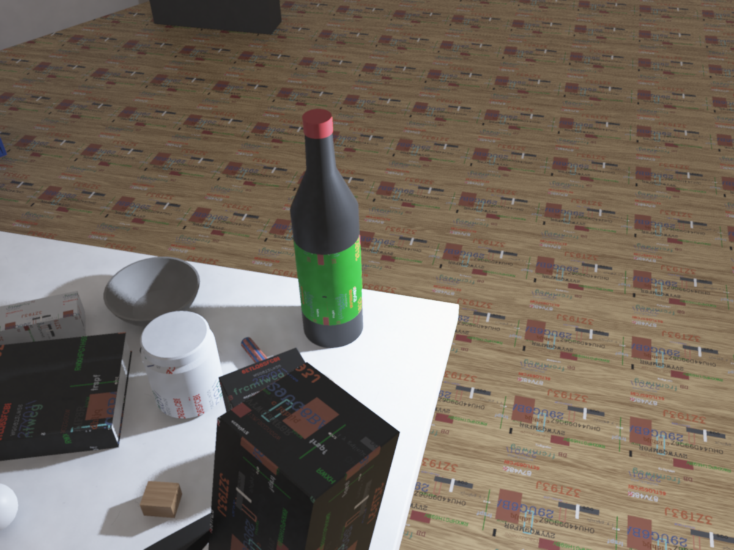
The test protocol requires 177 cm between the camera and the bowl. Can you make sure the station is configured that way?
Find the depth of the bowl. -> Close to 105 cm.
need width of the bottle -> Close to 7 cm.
